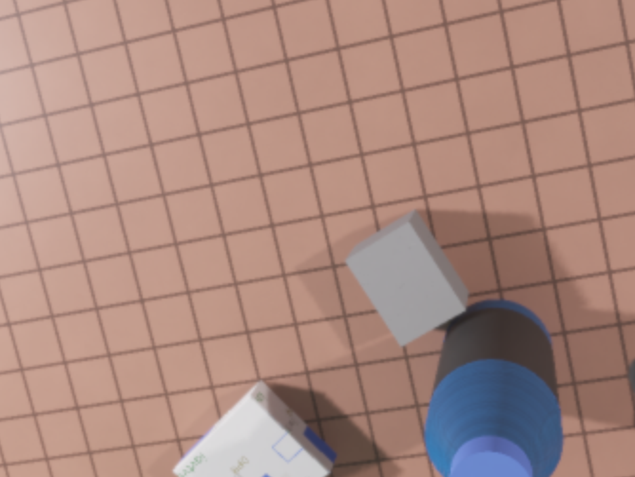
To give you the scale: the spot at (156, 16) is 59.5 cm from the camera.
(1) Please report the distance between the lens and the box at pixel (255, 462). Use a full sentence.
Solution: The range from the camera to the box at pixel (255, 462) is 62.1 cm.
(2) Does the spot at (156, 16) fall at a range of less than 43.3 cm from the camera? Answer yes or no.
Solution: no
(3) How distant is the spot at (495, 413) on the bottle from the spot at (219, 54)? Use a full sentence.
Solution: Between the spot at (495, 413) on the bottle and the spot at (219, 54), the distance is 28.5 cm.
